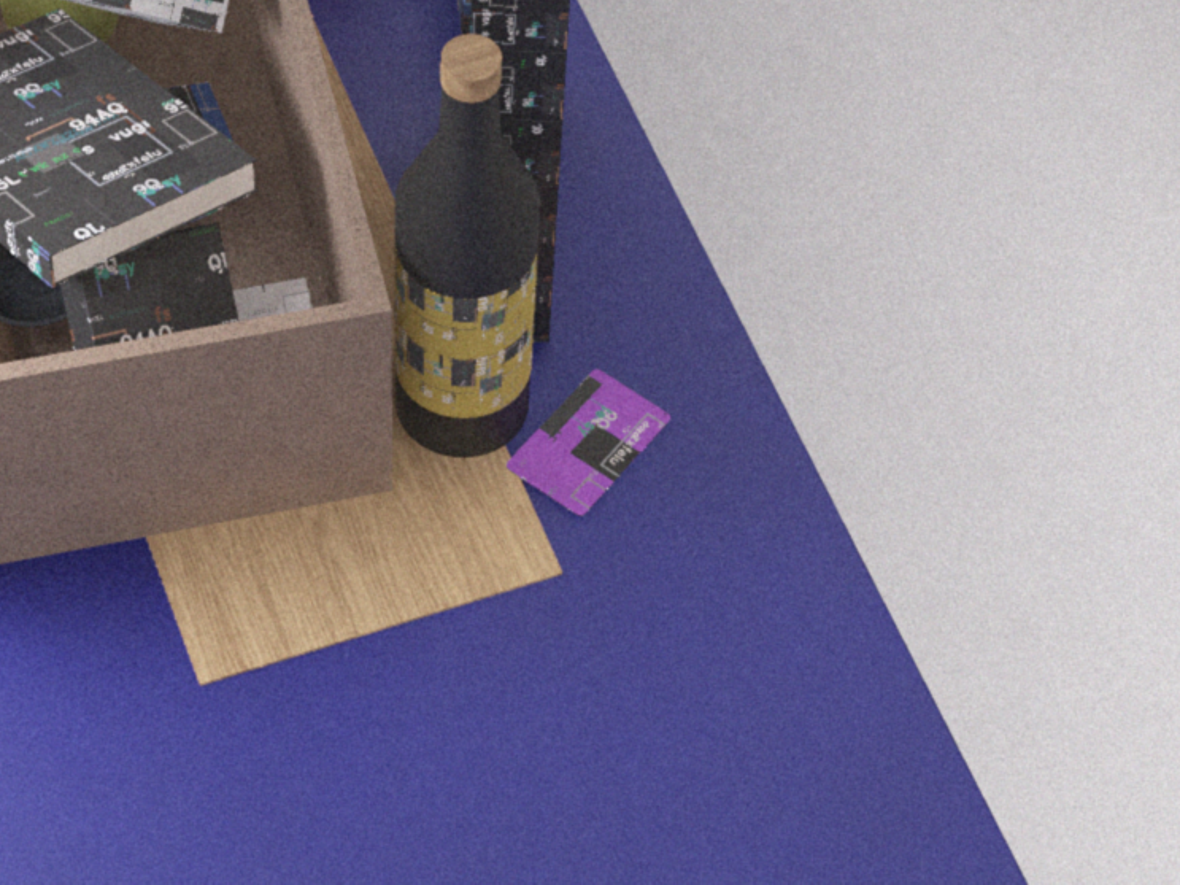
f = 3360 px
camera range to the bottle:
1.74 m
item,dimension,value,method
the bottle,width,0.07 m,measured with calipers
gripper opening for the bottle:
0.07 m
